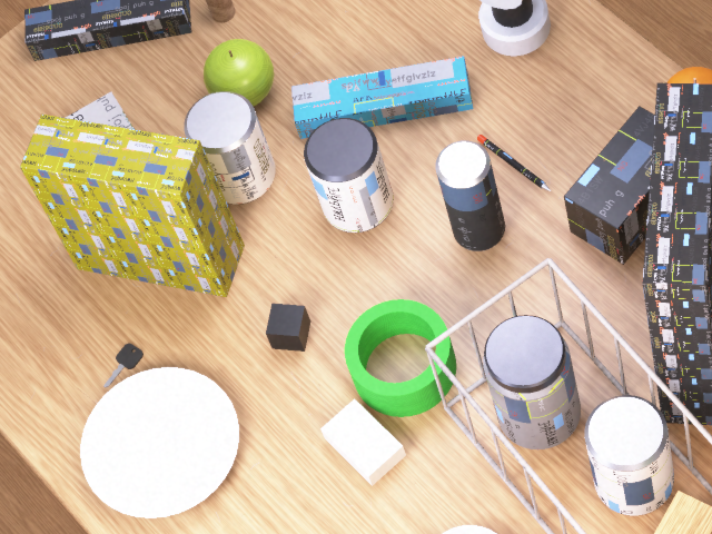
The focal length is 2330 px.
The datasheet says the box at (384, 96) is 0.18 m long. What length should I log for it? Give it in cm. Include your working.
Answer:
Real size: about 18.0 cm (from the question)
No estimate is needed, so the answer is 18.0 cm.
